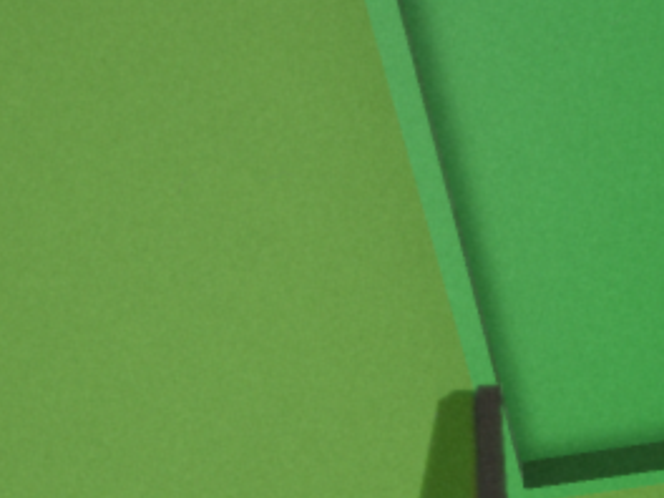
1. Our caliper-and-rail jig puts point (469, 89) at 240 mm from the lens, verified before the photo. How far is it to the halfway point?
120 mm
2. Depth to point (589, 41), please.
231 mm
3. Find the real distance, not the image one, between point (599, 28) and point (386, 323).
98 mm
